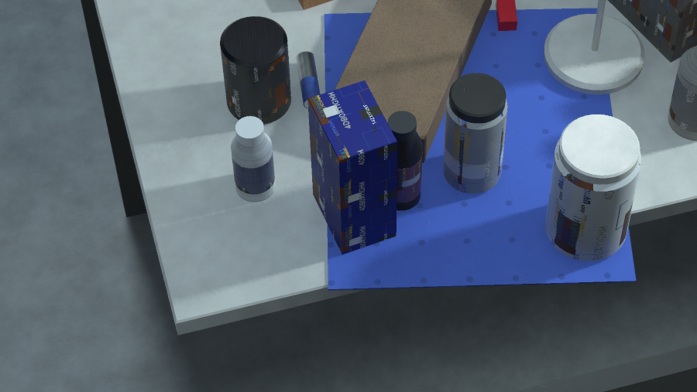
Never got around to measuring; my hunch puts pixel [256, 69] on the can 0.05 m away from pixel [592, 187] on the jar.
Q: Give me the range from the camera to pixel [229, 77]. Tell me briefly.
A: 1.9 m or so.
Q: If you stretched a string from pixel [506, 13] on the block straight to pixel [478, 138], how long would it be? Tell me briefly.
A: Around 0.27 m.
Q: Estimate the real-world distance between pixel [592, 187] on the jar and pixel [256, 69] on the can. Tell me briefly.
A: 0.4 m
